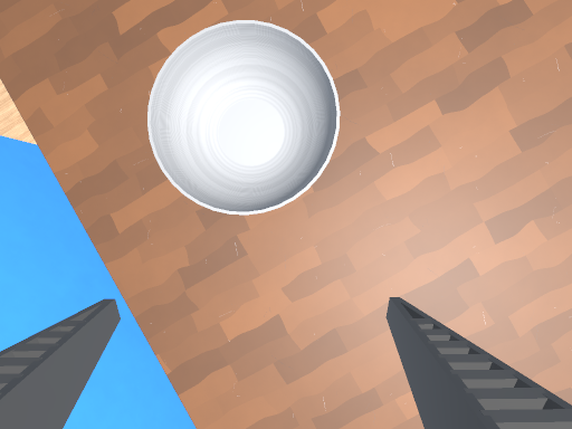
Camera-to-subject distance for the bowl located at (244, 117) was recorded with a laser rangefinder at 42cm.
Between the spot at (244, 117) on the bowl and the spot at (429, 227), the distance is 30.6cm.
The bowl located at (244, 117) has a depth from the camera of 42cm.
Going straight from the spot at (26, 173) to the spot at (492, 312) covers 122.1cm.
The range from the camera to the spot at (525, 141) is 40.6cm.
